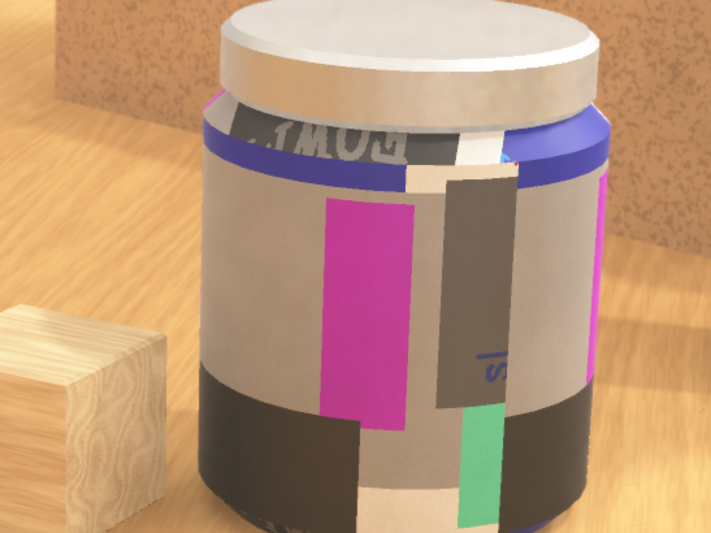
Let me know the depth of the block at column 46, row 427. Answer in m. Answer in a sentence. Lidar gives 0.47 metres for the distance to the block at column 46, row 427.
The block at column 46, row 427 has a depth from the camera of 0.47 metres.
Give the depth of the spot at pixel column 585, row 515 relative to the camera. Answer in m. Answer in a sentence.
The z-distance from the camera to the spot at pixel column 585, row 515 is 0.508 metres.
